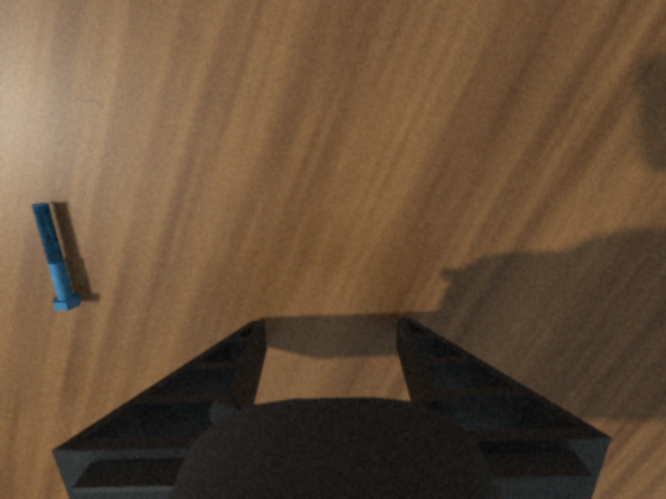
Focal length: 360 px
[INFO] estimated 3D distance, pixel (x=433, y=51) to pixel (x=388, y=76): 1.3 cm.
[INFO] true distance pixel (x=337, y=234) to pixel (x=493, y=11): 6.9 cm.
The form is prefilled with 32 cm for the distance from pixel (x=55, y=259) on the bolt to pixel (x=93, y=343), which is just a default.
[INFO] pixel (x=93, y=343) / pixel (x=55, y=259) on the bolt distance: 3.1 cm.
